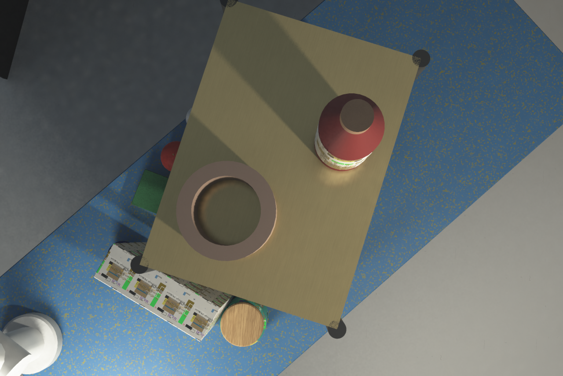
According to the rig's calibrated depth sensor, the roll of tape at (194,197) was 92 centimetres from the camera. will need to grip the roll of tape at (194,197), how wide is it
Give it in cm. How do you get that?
Depth = 92.0 cm (given)
Endpoints: (181, 233), (270, 188)
Span in pixels = sqrt((270 - 181)**2 + (233 - 188)**2) = 100 px
Focal length ~ 640 px
Physical span = depth * span in pixels / focal length = 92.0 * 100 / 640 = 14.4 cm
